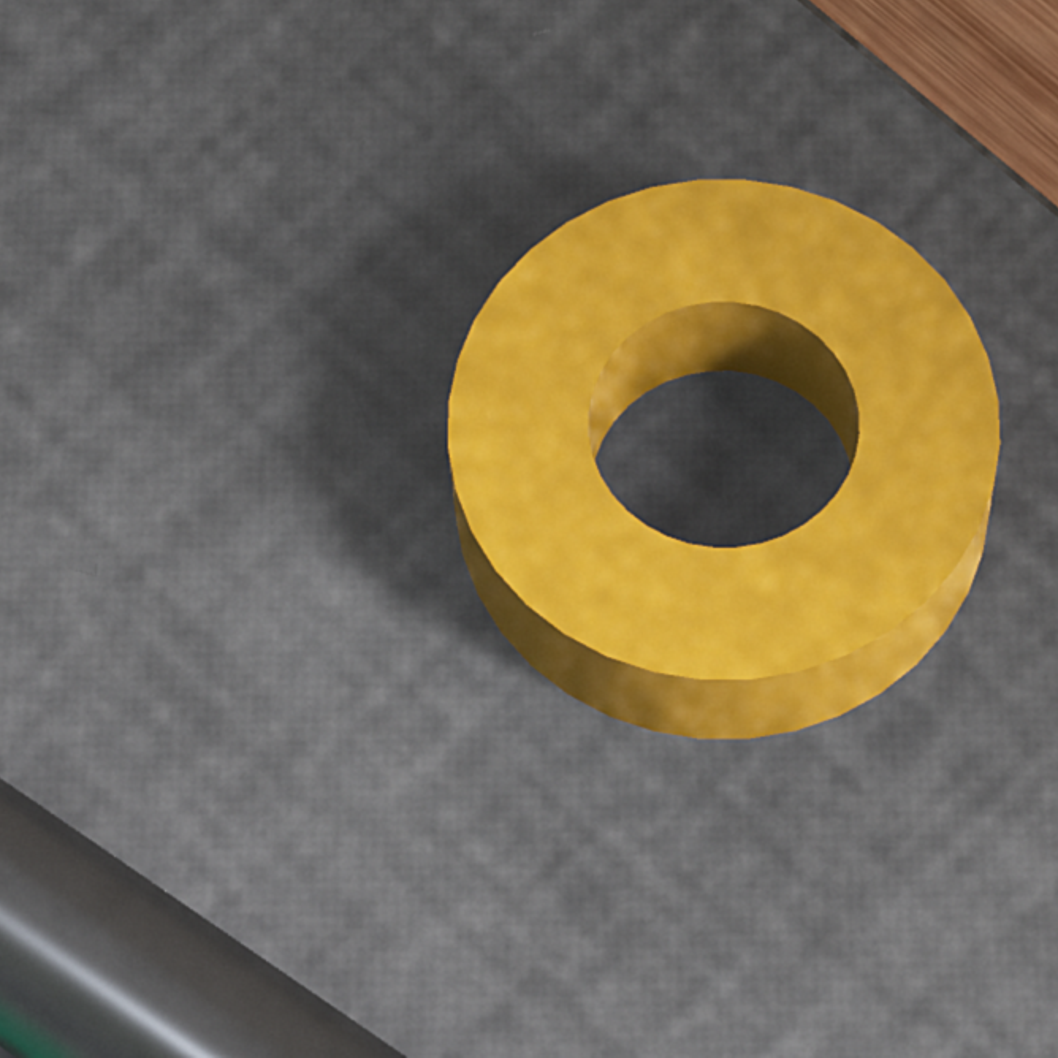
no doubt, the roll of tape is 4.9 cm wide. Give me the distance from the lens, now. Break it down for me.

Actual size ≈ 4.9 cm (your figure)
Opposite edges: (450, 460), (997, 460)
Apparent size = 997 - 450 = 547 px
Focal length ≈ 4490 px
Depth = focal length * actual size / apparent size = 4490 * 4.9 / 547 = 40.2 cm
